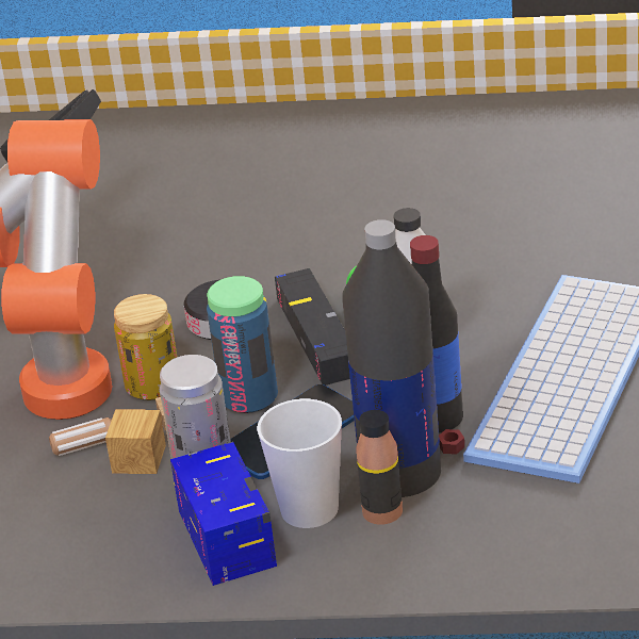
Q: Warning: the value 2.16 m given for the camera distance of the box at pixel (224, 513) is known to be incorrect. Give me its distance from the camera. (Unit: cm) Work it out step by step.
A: Physical size ≈ 14.2 cm
Edges: (205, 450), (243, 575)
Size in pixels = √((243 - 205)² + (575 - 450)²) = 131 px
Focal length ≈ 2020 px
Distance = focal length · physical size / size in pixels = 2020 · 14.2 / 131 = 219.0 cm
